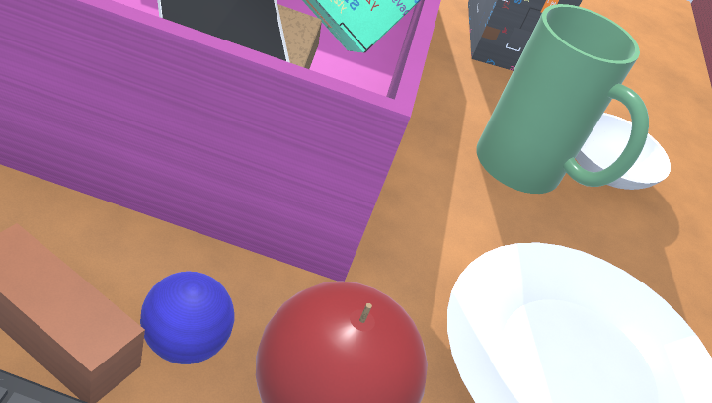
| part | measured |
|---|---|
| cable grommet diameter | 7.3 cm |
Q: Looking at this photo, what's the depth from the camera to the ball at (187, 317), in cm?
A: 32.1
